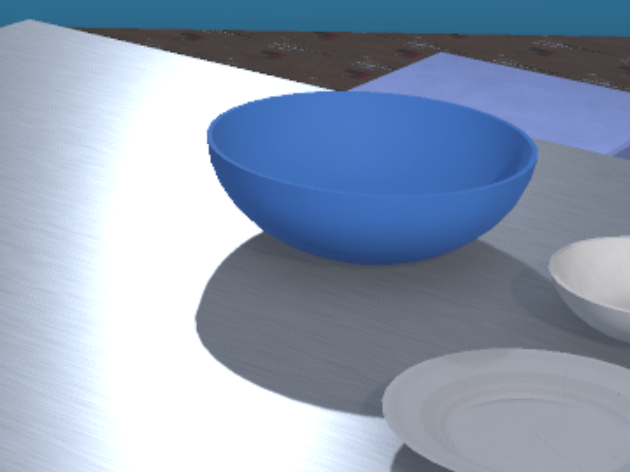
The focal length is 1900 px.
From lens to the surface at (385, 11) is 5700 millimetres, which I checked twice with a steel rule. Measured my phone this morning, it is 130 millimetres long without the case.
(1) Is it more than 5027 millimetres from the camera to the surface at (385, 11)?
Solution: yes
